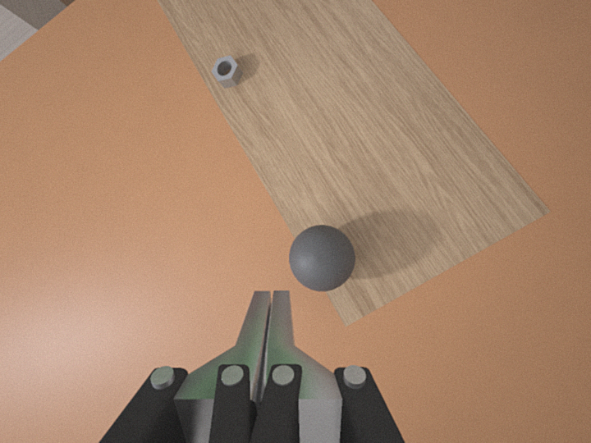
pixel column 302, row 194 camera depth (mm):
357
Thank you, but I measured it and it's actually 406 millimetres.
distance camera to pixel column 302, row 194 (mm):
406
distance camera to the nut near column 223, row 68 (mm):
457
